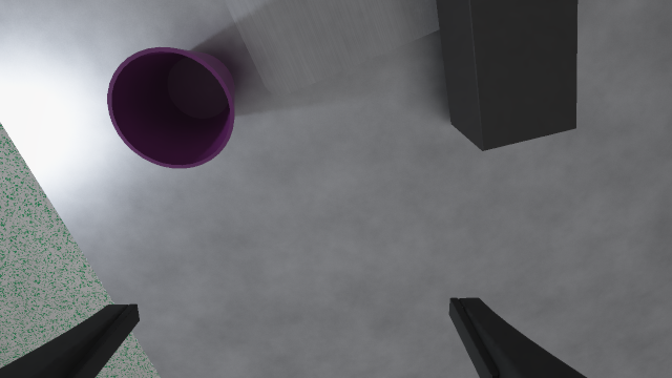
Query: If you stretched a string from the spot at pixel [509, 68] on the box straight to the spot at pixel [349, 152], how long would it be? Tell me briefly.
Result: They're about 169 millimeters apart.
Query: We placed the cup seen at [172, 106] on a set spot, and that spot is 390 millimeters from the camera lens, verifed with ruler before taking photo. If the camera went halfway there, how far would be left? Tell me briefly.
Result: That comes to 195 millimeters.
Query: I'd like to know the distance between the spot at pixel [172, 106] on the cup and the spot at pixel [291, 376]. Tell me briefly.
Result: Straight line: 376 millimeters.
